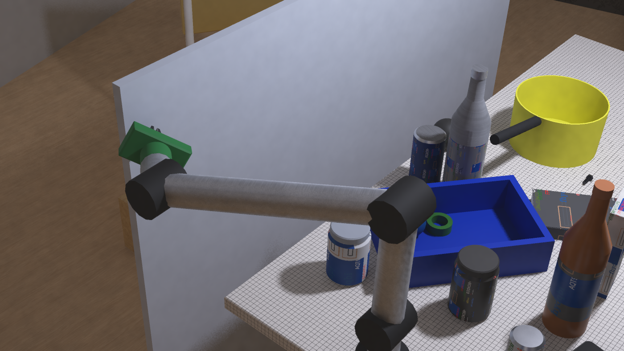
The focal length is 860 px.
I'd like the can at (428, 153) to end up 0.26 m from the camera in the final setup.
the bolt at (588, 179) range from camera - 1.81 m
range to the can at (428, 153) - 1.72 m
